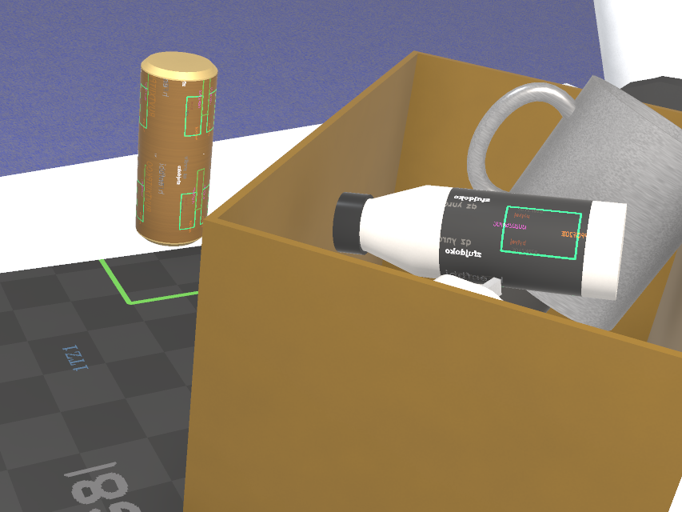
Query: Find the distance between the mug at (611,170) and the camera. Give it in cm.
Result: 48.1
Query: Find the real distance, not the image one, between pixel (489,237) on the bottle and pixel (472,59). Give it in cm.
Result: 345.8
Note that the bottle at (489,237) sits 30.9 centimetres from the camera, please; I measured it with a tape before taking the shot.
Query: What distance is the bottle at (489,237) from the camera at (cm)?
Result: 30.9
